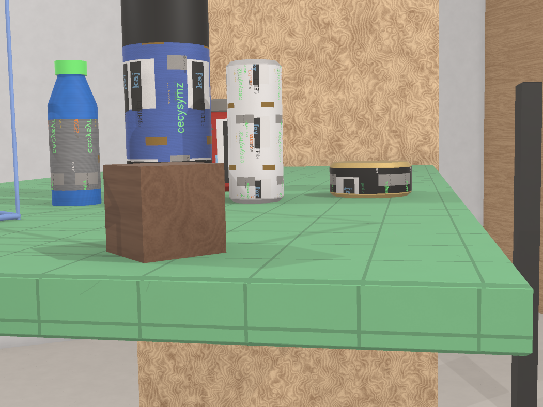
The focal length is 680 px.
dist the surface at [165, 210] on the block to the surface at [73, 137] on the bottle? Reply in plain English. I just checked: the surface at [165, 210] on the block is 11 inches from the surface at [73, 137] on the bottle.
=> Straight line: 11 inches.
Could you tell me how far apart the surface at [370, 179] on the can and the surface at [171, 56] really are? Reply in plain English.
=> 7.4 inches
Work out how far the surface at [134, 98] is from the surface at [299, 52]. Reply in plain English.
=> 27.9 inches
